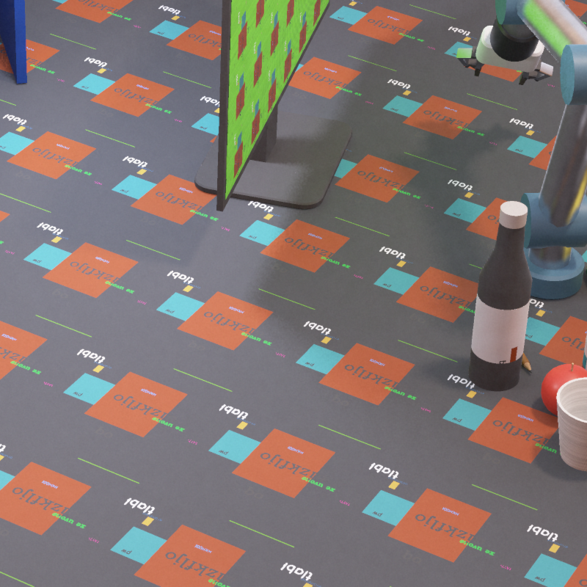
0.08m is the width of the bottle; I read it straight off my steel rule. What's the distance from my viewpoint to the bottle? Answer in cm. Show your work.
Real size ≈ 8.0 cm (your figure)
Edge pixels: (477, 293), (529, 299)
Size in the image = √((529 − 477)² + (299 − 293)²) = 52 px
Focal length ≈ 2190 px
Depth = focal length × real size ÷ size in the image = 2190 × 8.0 ÷ 52 = 336.9 cm
